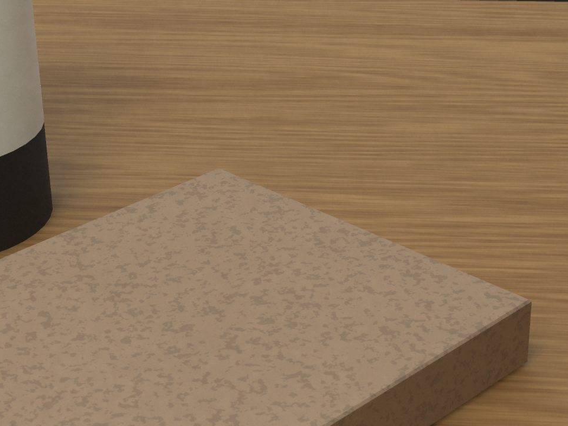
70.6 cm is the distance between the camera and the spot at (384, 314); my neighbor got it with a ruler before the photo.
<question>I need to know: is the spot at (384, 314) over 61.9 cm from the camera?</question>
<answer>Yes</answer>
